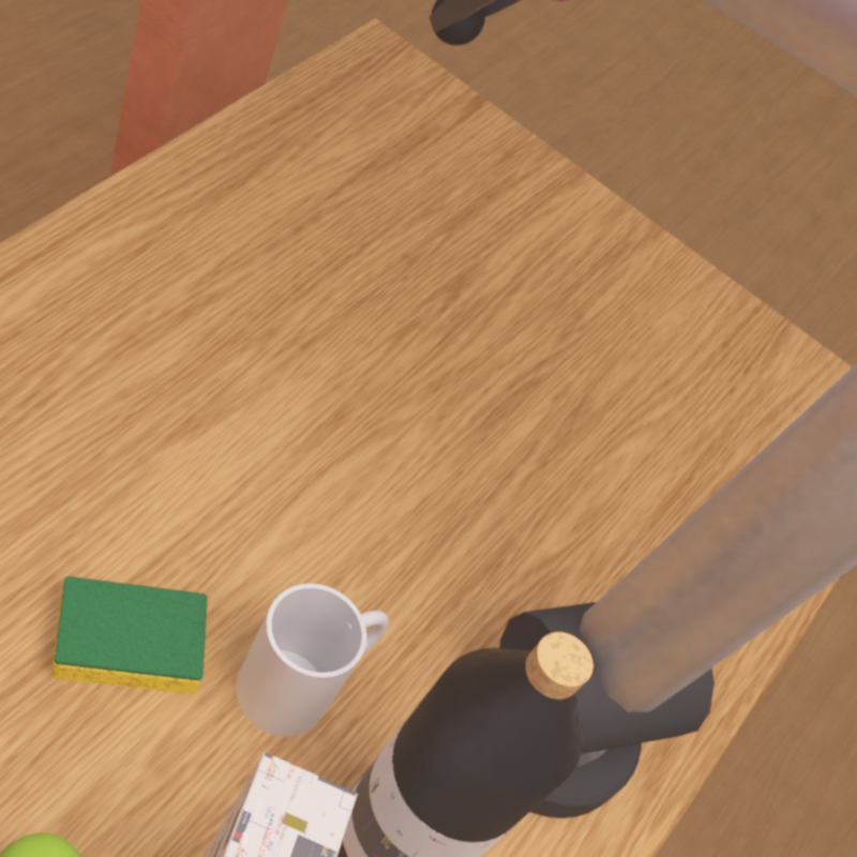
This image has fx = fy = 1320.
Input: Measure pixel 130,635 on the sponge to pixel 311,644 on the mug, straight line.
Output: I'd say 134 millimeters.
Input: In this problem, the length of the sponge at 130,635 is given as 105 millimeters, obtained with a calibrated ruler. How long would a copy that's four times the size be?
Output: That would be 420 millimeters.
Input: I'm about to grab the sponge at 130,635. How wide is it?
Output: 72 millimeters wide.
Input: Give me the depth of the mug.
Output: 971 millimeters.
